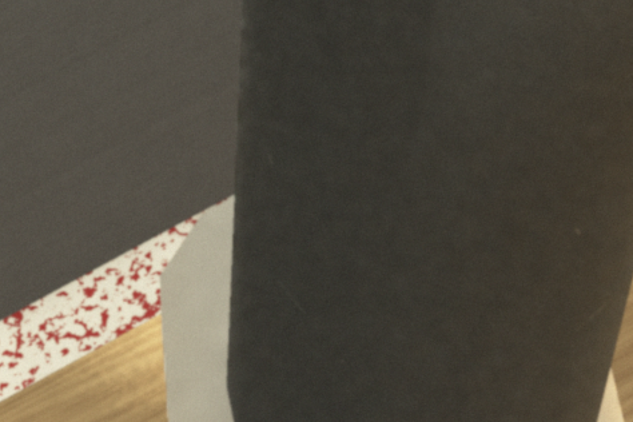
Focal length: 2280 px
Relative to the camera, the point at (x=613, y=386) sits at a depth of 547 mm.
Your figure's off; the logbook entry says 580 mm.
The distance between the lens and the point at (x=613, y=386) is 580 mm.
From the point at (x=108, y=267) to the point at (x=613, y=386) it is 1108 mm.
